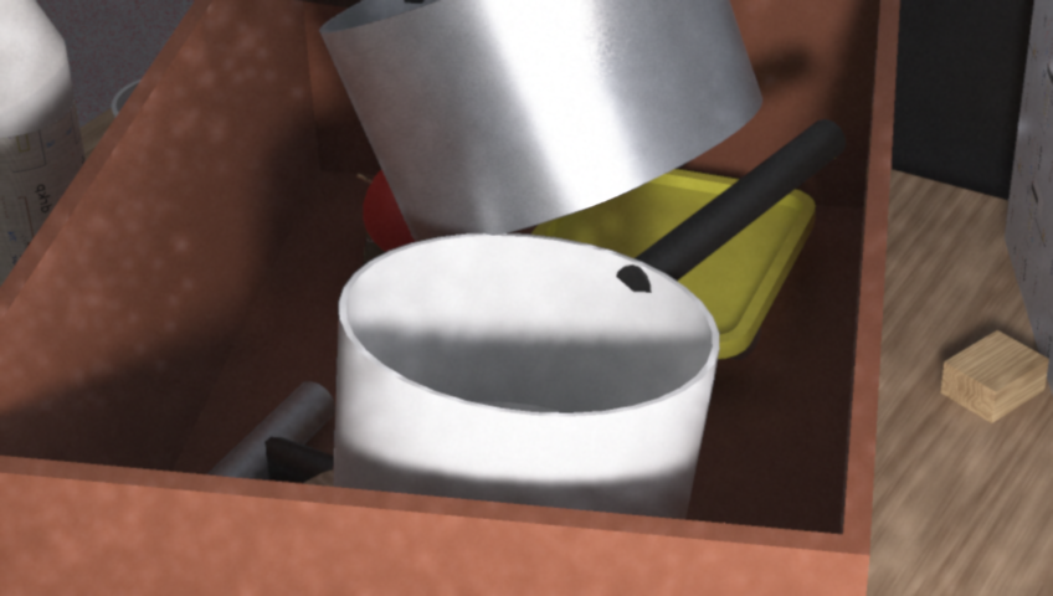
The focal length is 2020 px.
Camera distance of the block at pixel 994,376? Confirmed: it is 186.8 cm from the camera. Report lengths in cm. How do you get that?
Distance from the camera = 186.8 cm (given)
Answer: 186.8 cm
